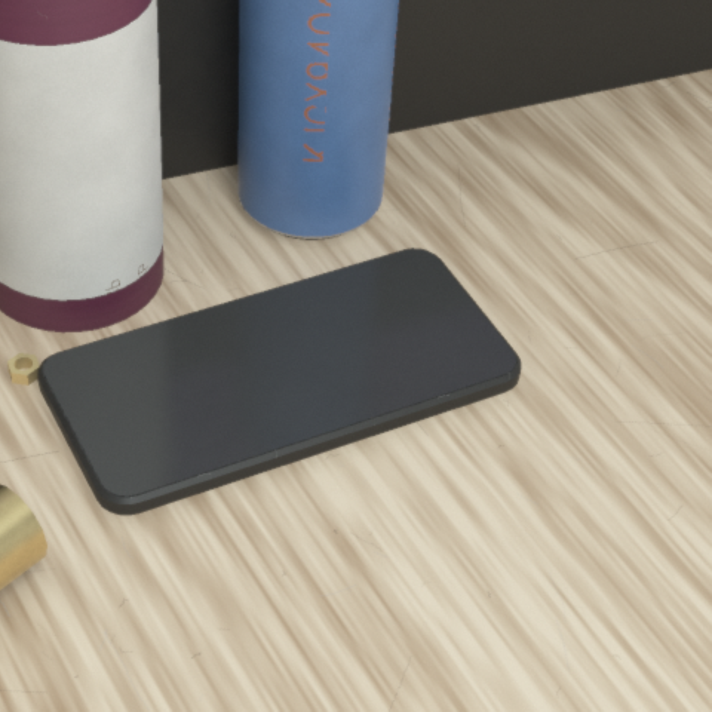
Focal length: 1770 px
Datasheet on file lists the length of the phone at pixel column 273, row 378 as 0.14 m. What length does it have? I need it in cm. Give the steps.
Real size = 14.0 cm (from the question)
Answer: 14.0 cm
